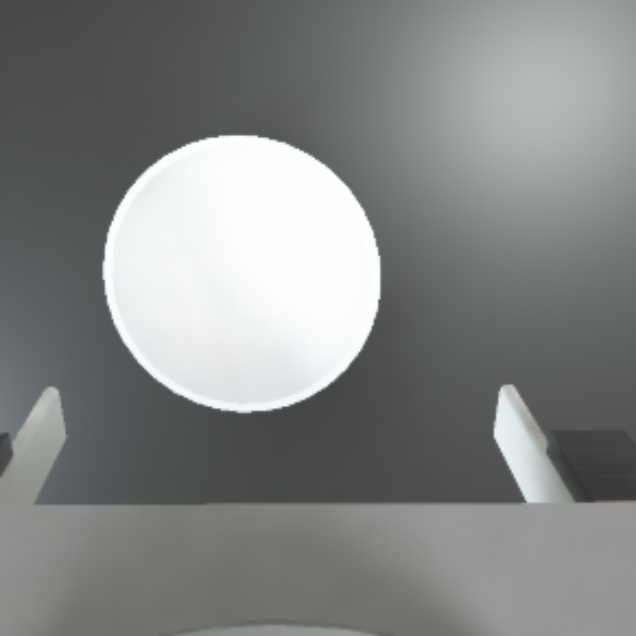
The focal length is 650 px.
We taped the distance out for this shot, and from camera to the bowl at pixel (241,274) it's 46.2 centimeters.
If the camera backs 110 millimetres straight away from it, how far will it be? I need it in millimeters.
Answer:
572
